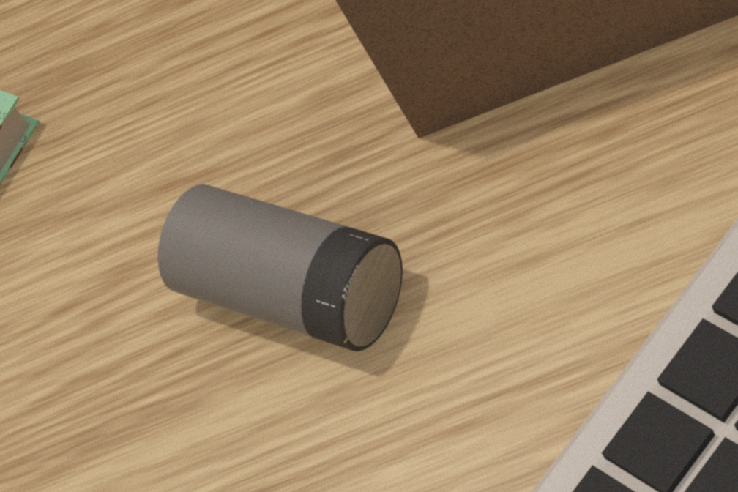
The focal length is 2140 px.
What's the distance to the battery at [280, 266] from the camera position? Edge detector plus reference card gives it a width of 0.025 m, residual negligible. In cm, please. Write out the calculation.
Real span ≈ 2.5 cm, as given
Endpoints: (261, 320), (297, 211)
Span in the image = √((297 − 261)² + (320 − 211)²) = 115 px
Depth = focal length × real span ÷ span in the image = 2140 × 2.5 ÷ 115 = 46.5 cm
